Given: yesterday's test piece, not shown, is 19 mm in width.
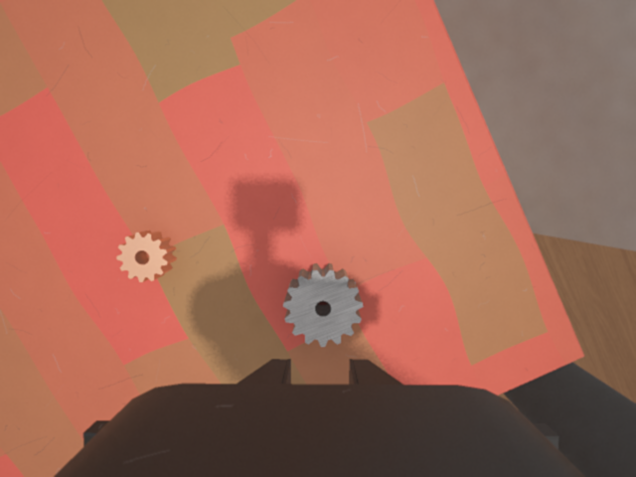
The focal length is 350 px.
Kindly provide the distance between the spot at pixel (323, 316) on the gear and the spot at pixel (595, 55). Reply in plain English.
Estimated: 327 mm.
